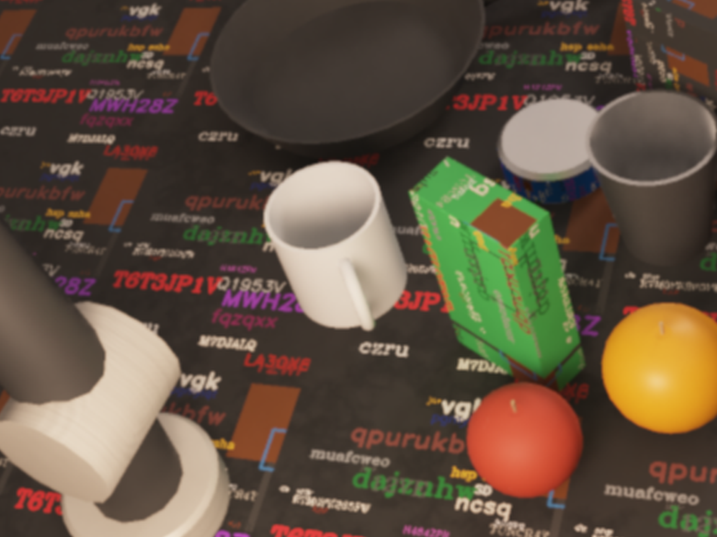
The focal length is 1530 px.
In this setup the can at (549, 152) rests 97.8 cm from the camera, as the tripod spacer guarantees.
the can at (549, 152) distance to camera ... 97.8 cm
